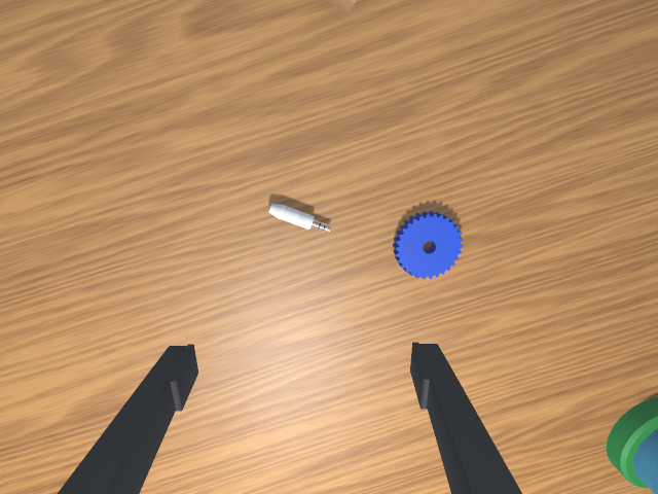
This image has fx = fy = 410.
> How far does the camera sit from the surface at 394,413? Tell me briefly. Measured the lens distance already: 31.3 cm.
The camera is 31.3 cm from the surface at 394,413.
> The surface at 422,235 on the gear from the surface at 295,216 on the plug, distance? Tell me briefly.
I get 8.1 cm.
